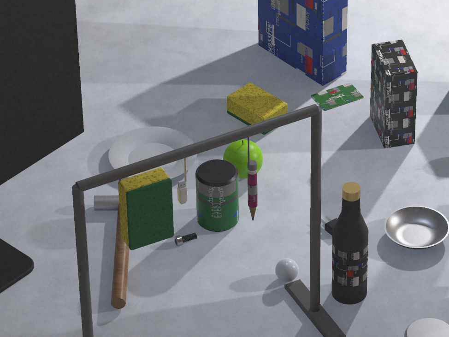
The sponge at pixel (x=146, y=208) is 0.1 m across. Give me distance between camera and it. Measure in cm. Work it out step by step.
True span = 10.0 cm (from the question)
Endpoints: (119, 210), (172, 207)
Span in pixels = √((172 - 119)² + (210 - 207)²) = 53 px
Focal length ≈ 2440 px
Depth = focal length · true span / span in pixels = 2440 · 10.0 / 53 = 460.4 cm
